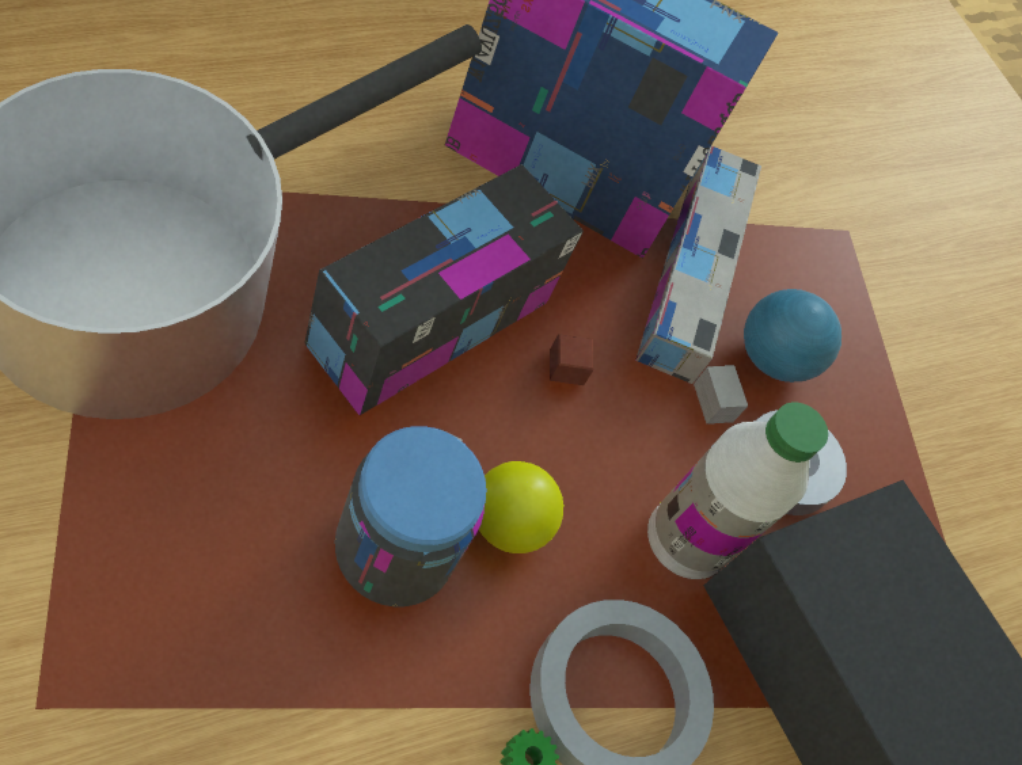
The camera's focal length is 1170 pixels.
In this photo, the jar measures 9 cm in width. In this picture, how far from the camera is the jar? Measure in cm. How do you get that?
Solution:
True size = 9.0 cm (given)
Edges: (347, 496), (472, 537)
Apparent size = sqrt((472 - 347)**2 + (537 - 496)**2) = 132 px
Distance from the camera = focal length * true size / apparent size = 1170 * 9.0 / 132 = 79.8 cm
